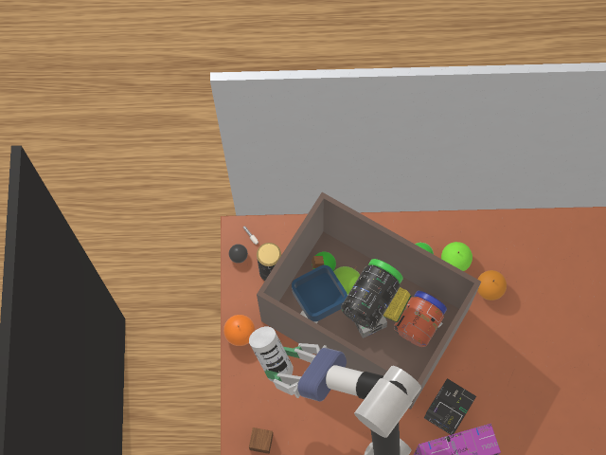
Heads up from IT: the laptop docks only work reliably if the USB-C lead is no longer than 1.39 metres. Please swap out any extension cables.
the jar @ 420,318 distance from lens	2.57 metres
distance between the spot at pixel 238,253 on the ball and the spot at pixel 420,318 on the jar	0.43 metres
